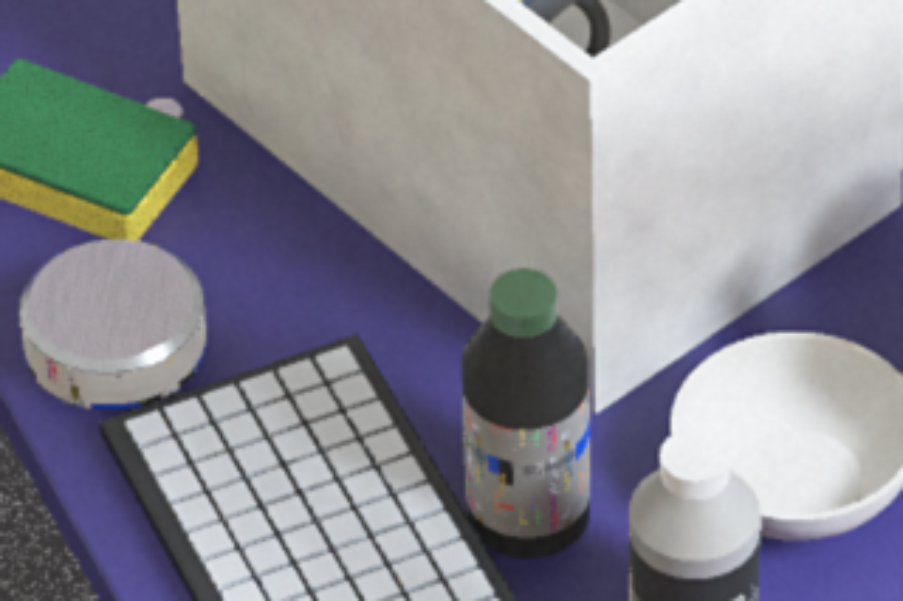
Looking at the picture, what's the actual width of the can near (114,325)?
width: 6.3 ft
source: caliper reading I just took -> 6.3 ft can't be right. It looks like about 0.3 ft.
